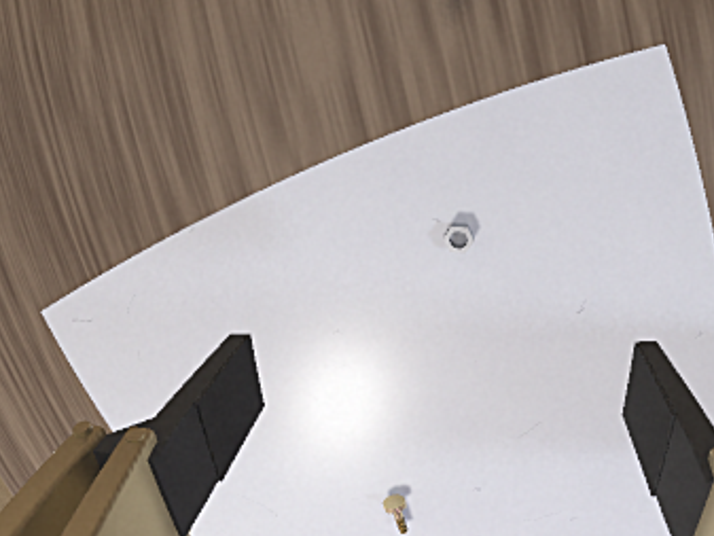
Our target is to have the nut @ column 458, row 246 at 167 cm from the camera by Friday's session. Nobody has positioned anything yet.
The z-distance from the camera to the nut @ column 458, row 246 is 25.6 cm.
